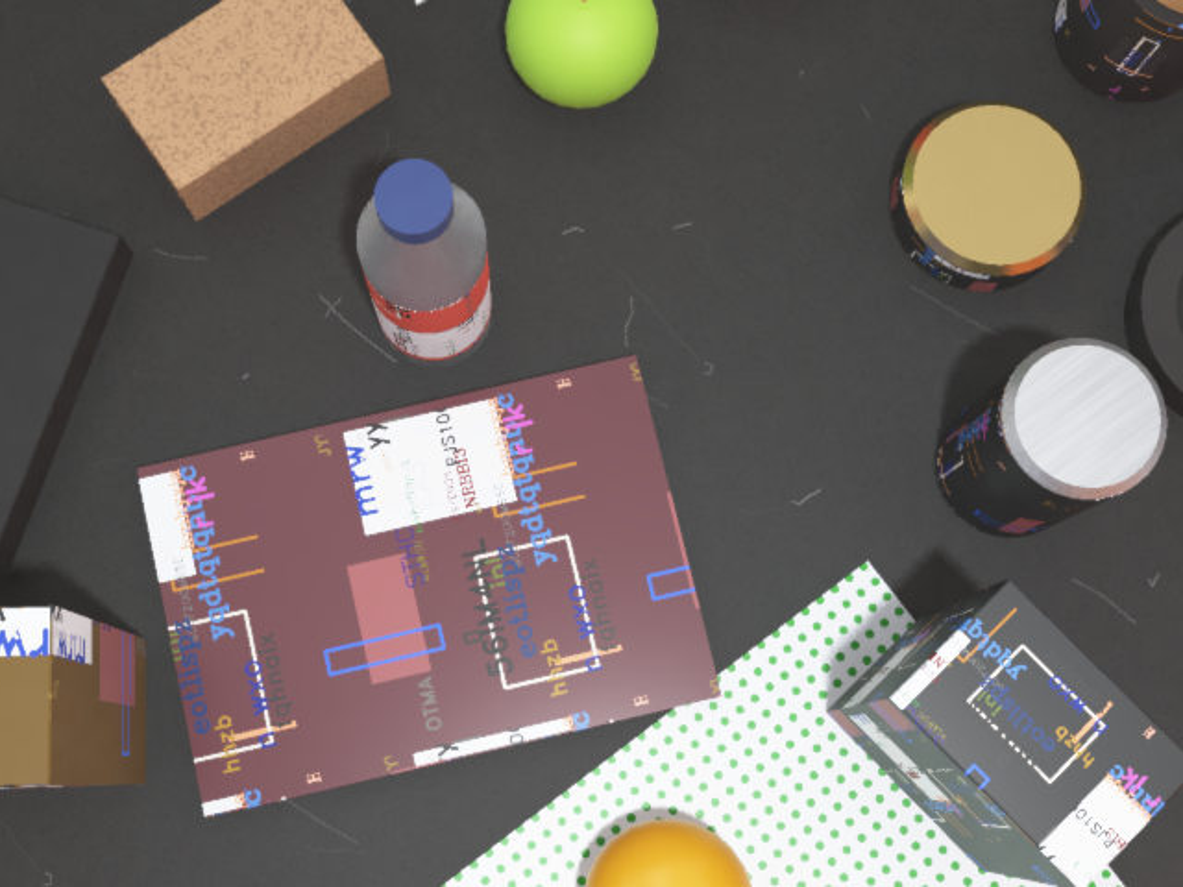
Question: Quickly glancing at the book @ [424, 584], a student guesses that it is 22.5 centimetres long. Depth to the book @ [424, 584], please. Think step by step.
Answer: True size ≈ 23.5 cm
Opposite edges: (173, 642), (677, 524)
Size in the image = √((677 - 173)² + (642 - 524)²) = 518 px
Focal length ≈ 1750 px
Distance from the camera = focal length · true size / size in the image = 1750 · 23.5 / 518 = 79.4 cm
